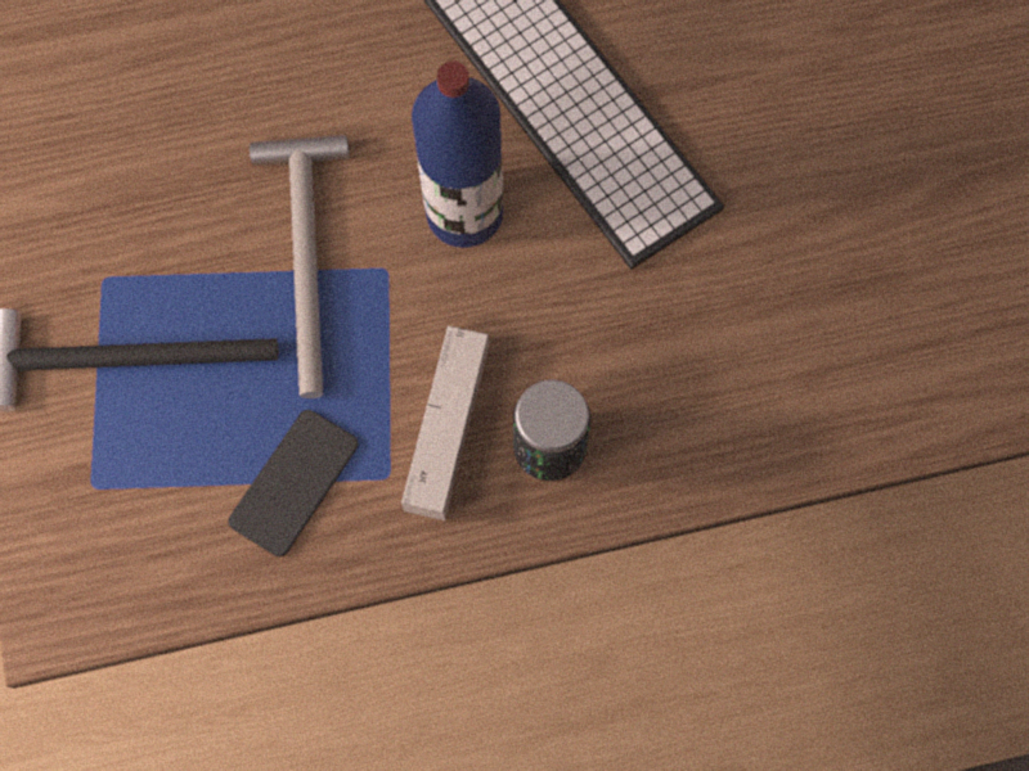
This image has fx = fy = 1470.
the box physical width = 0.05 metres
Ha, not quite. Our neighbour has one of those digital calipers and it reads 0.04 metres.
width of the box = 0.04 metres
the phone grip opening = 0.06 metres
